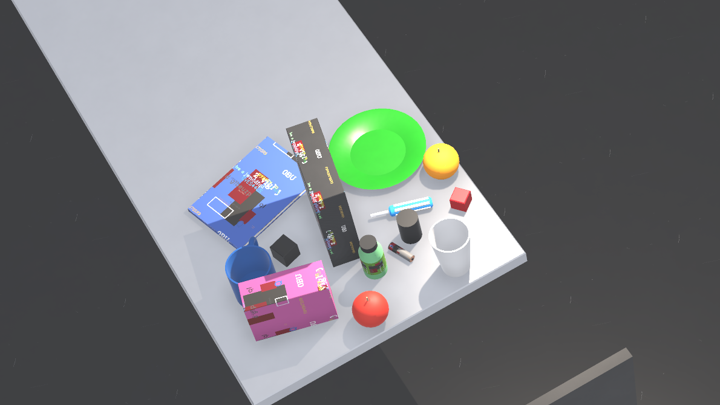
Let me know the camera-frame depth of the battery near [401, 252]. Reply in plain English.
I'd say 3.44 m.
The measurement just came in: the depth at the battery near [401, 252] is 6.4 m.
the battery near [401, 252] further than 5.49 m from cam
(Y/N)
Y.
